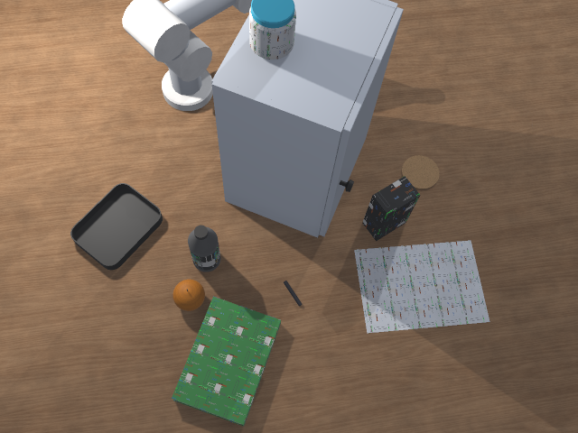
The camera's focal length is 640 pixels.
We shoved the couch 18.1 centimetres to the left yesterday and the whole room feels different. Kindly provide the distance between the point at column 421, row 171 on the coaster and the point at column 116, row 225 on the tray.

79 centimetres

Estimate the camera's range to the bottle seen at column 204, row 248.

142.4 centimetres

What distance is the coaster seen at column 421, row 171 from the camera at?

167.6 centimetres

